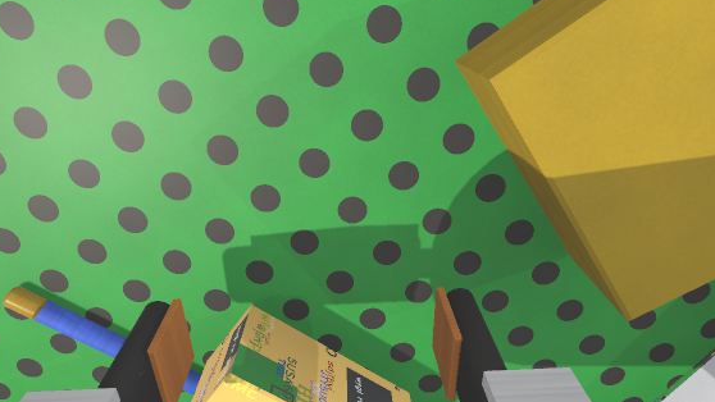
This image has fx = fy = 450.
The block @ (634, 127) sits 98 millimeters from the camera.
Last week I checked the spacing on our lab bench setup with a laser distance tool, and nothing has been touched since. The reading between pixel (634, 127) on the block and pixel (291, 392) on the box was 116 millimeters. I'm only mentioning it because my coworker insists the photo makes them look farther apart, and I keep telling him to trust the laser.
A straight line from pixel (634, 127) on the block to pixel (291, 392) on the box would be 116 millimeters long.
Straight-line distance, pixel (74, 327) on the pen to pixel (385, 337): 109 millimeters.
